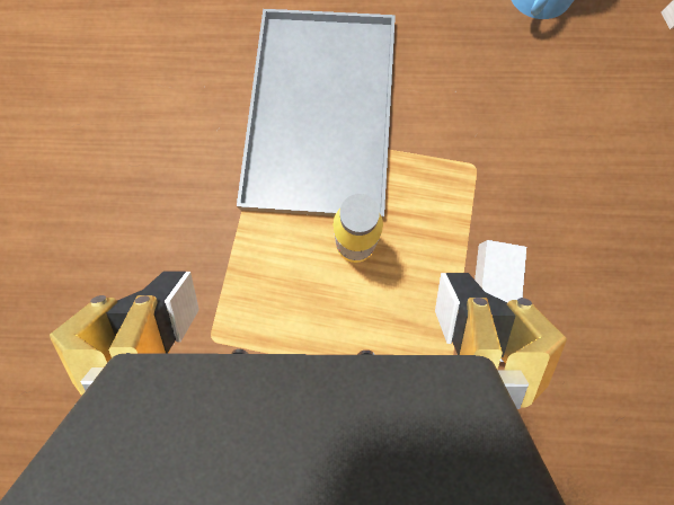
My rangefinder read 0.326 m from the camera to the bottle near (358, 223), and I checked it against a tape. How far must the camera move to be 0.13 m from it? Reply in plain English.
That comes to 0.196 m.
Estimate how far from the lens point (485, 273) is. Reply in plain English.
That's 0.433 m.
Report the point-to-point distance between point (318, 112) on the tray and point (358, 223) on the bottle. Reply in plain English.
I get 0.253 m.
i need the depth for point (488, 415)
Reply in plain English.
It's 0.092 m away.
